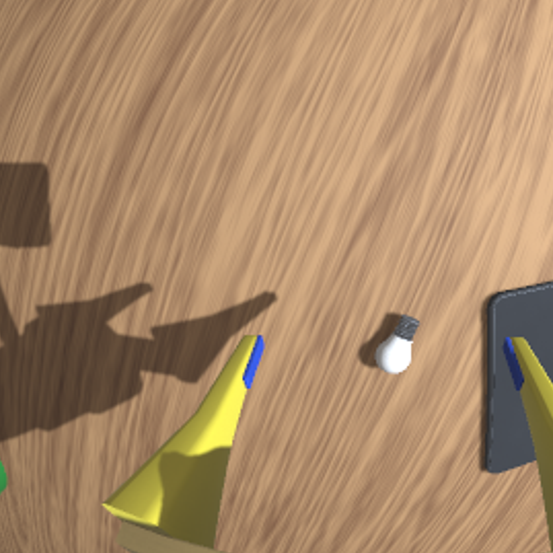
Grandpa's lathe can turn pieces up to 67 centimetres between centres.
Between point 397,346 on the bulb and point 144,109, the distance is 20 centimetres.
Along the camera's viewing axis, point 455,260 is 21.2 centimetres out.
